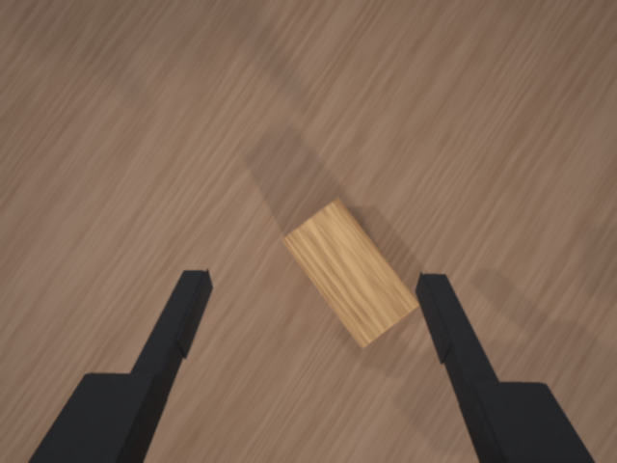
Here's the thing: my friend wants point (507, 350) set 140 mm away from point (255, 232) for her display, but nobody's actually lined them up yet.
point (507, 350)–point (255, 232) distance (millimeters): 172
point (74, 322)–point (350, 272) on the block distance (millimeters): 181
